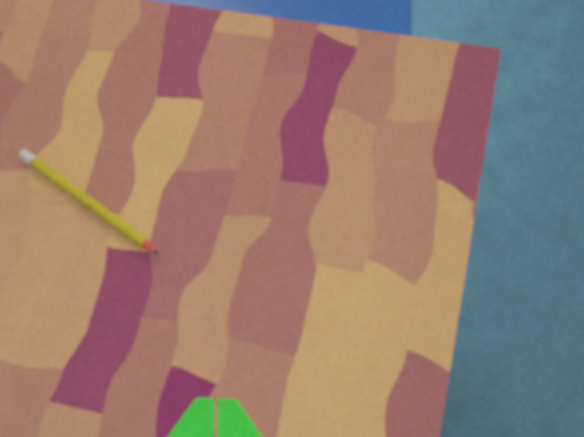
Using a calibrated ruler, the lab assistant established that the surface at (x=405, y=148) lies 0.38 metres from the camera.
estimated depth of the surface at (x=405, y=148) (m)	0.38
